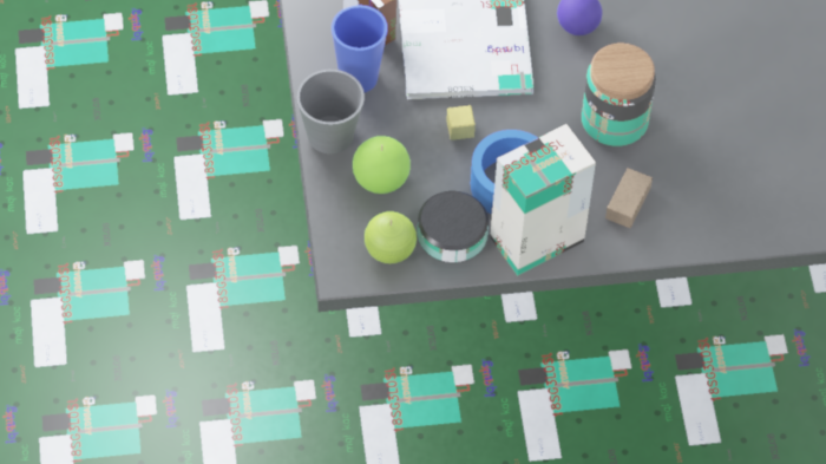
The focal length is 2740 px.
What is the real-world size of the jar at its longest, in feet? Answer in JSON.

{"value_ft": 0.4}

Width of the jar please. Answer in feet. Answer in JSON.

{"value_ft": 0.3}

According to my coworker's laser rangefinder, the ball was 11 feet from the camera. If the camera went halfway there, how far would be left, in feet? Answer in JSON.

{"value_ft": 5.5}

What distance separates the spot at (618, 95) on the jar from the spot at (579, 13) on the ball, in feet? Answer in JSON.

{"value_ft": 0.6}

